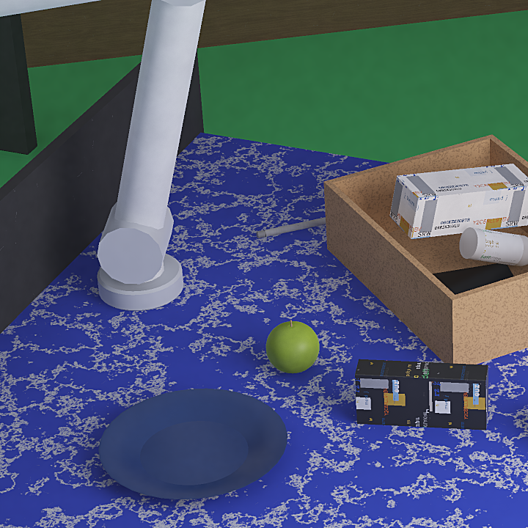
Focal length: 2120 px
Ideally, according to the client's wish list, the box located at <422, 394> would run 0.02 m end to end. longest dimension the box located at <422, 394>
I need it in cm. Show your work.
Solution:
Depth: about 286.5 cm
Opposite edges: (355, 391), (487, 397)
Apparent span = sqrt((487 - 355)^2 + (397 - 391)^2) = 132 px
Actual span = depth * apparent span / focal length = 286.5 * 132 / 2120 = 17.8 cm
